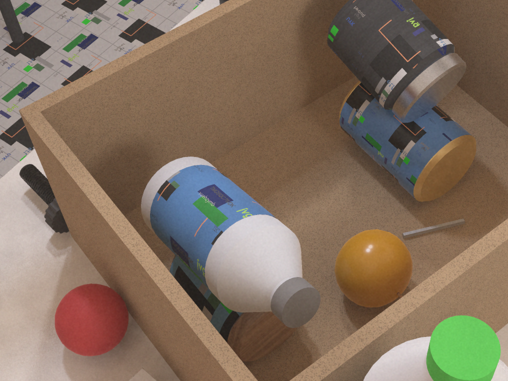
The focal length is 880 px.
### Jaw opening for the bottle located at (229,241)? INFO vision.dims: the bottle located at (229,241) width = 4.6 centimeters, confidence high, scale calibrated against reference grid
4.6 centimeters

